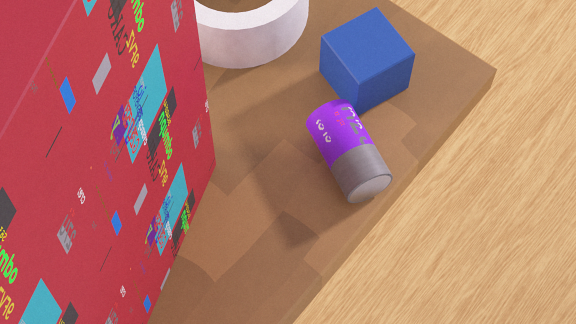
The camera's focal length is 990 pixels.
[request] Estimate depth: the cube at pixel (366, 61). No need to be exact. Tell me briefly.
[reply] Roughly 0.64m.
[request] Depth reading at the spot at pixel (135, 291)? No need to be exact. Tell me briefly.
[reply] Roughly 0.56m from the viewpoint.
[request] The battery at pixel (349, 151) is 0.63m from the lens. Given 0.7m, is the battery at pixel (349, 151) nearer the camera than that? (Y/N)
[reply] Y
